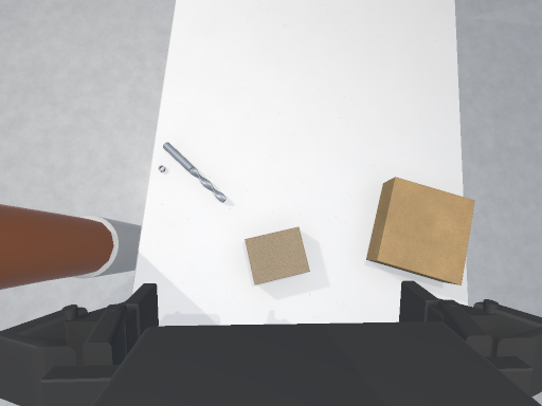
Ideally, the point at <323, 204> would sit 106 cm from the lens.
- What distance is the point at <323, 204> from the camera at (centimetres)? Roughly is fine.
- 45 cm
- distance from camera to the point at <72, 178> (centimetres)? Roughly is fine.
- 129 cm
